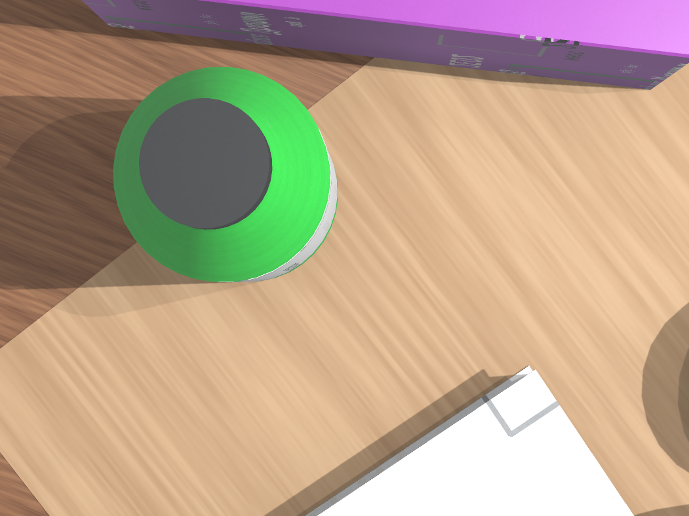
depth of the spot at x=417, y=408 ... 62.8 cm.
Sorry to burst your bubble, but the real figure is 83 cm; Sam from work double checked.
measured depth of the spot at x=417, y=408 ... 83 cm.
